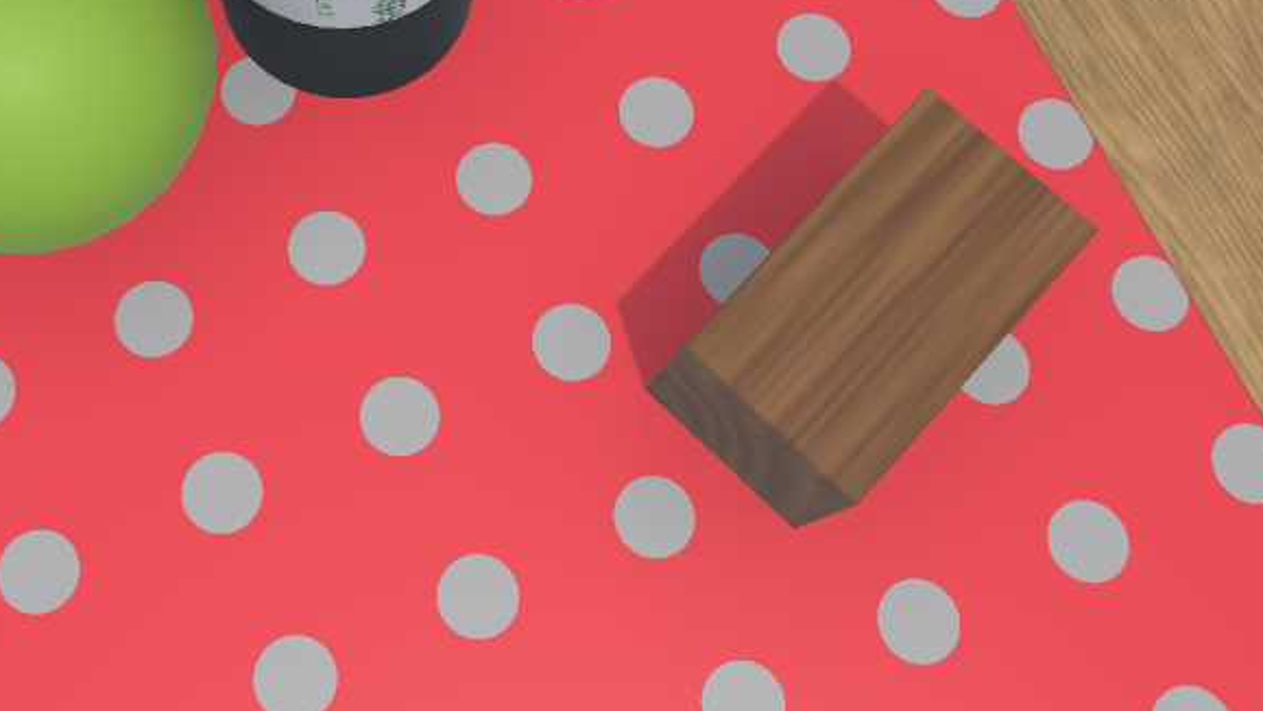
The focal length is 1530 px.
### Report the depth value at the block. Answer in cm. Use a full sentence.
The camera sees the block at a depth of 29.1 cm.

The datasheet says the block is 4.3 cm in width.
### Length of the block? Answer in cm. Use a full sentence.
Along its longest axis, the block measures 8.5 cm.

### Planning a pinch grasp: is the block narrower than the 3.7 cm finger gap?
no

